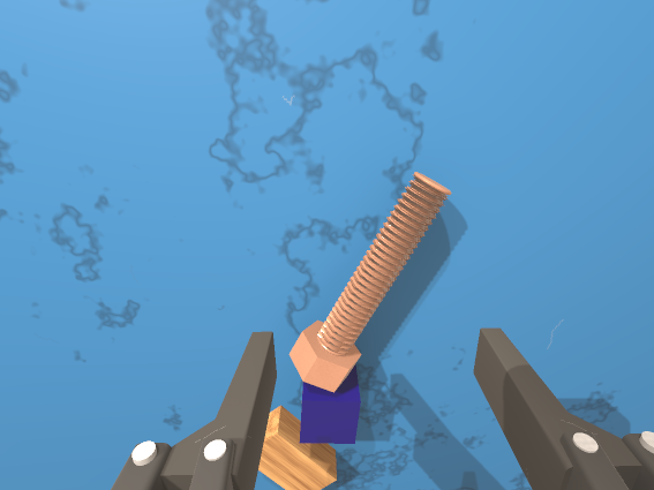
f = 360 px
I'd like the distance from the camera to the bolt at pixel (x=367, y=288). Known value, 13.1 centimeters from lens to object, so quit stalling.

13.1 centimeters

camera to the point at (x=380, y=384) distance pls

about 17.3 centimeters

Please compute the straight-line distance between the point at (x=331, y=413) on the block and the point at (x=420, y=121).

about 11.8 centimeters

